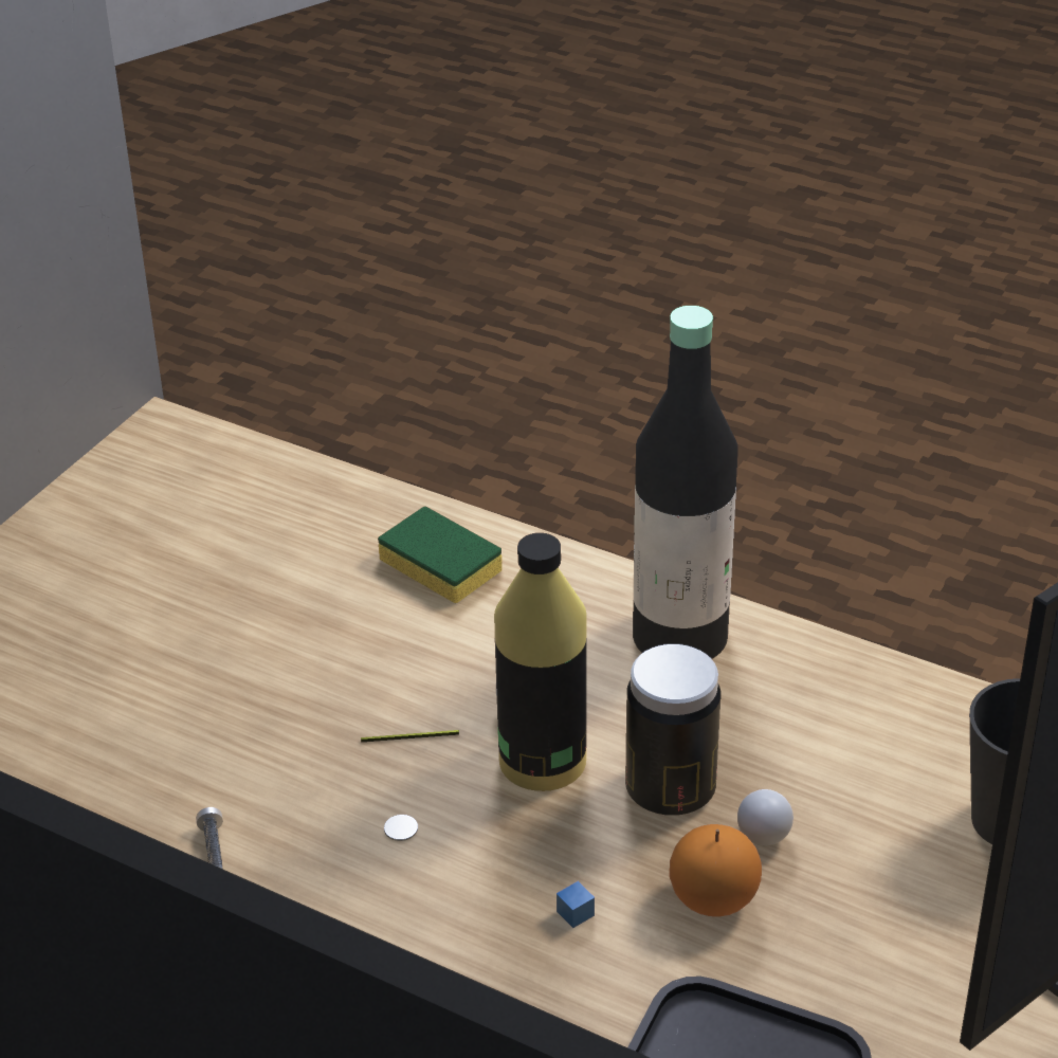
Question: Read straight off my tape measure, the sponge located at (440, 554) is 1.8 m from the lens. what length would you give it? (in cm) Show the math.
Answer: Depth = 180.0 cm (your figure)
Edge pixels: (394, 527), (487, 581)
Apparent size = √((487 - 394)² + (581 - 527)²) = 108 px
Focal length ≈ 2200 px
Physical size = depth · apparent size / focal length = 180.0 · 108 / 2200 = 8.8 cm
